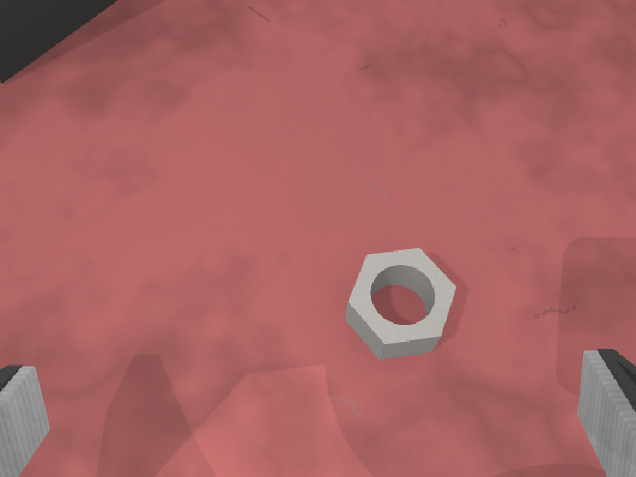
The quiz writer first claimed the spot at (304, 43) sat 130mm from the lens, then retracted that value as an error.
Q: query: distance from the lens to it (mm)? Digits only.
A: 176
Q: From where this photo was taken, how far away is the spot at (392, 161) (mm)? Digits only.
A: 160
